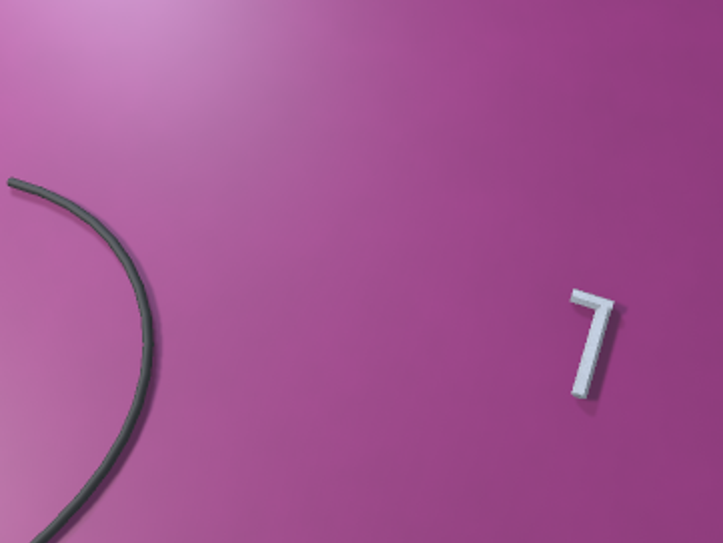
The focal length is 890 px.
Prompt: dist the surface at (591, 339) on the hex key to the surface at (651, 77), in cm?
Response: 17.2 cm.

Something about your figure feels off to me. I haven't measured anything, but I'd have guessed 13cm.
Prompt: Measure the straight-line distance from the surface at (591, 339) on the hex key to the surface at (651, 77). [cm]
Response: 17.2 cm.

